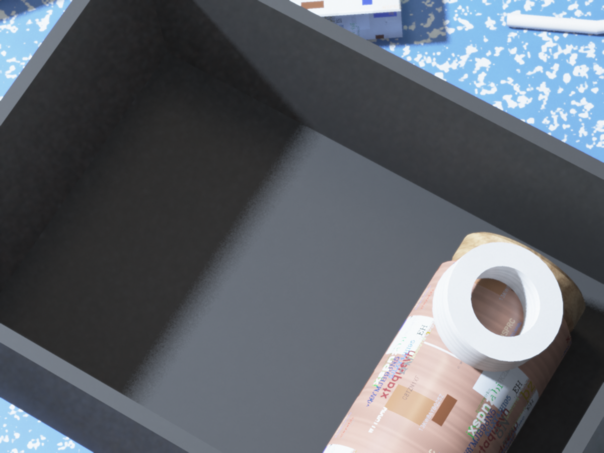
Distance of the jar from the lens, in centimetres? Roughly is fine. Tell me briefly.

Somewhere near 99 centimeters.

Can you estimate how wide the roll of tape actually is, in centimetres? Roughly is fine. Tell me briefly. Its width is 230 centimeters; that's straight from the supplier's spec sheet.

230 centimeters can't be right. It looks like about 6 centimeters.

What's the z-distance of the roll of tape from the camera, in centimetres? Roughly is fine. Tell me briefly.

99 centimeters from the camera.

